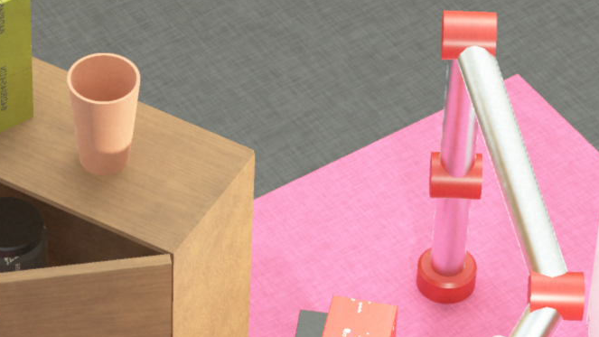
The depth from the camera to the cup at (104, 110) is 3.3 meters.
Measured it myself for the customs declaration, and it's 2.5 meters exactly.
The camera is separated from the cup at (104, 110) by 2.5 meters.
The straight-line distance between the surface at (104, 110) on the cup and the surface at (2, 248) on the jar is 0.2 meters.
